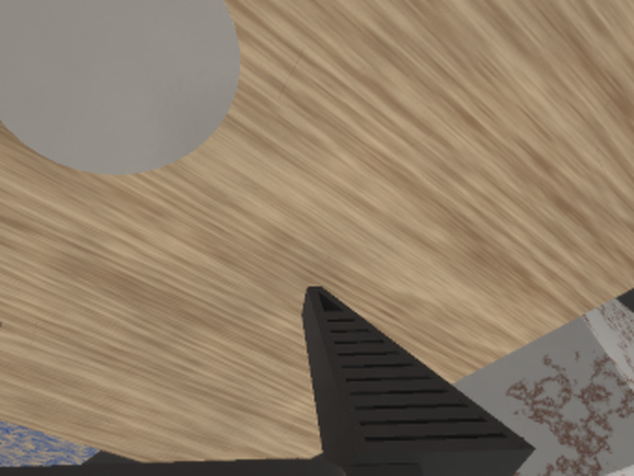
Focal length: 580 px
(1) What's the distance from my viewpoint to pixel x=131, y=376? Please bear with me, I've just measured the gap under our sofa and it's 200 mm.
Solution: 346 mm.
